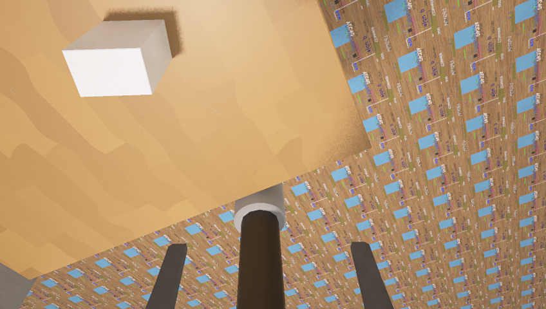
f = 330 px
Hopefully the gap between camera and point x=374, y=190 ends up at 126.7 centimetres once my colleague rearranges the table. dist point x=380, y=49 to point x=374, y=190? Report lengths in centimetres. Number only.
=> 75.1
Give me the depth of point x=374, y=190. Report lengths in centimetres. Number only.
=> 171.5
